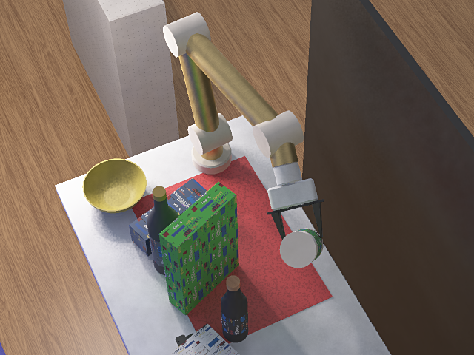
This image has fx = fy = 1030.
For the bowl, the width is 0.16 m.
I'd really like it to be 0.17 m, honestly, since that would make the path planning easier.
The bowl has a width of 0.16 m.
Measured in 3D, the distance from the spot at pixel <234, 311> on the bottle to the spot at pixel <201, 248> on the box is 0.16 m.
